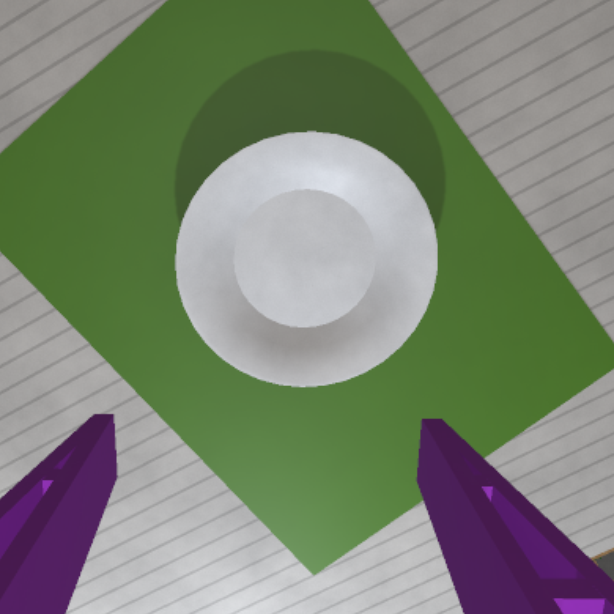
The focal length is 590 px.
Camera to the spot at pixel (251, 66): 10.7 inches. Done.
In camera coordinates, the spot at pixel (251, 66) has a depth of 10.7 inches.
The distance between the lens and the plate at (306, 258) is 11.8 inches.
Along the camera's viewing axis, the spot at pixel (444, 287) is 12.4 inches out.
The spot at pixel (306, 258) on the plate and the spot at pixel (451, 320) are 3.3 inches apart.
